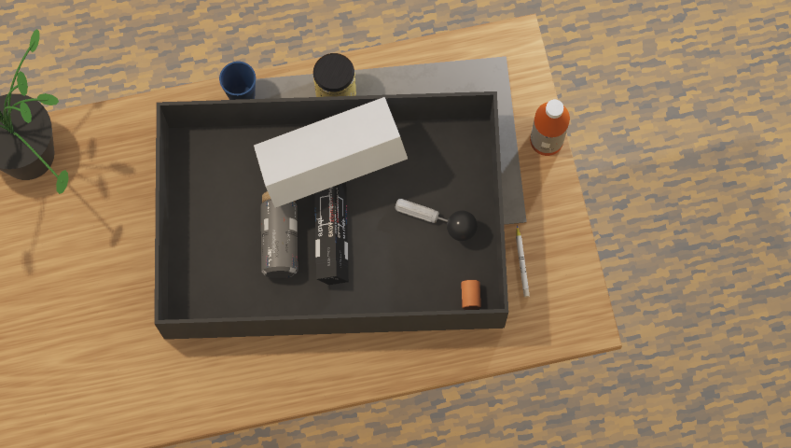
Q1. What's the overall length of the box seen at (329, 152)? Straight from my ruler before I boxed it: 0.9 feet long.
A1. The longest visible dimension of the box seen at (329, 152) is 0.9 feet.

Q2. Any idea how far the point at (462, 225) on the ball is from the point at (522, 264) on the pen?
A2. Measured point to point, the point at (462, 225) on the ball and the point at (522, 264) on the pen are 0.5 feet apart.

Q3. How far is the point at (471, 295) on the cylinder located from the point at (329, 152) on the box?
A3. Measured point to point, the point at (471, 295) on the cylinder and the point at (329, 152) on the box are 1.3 feet apart.

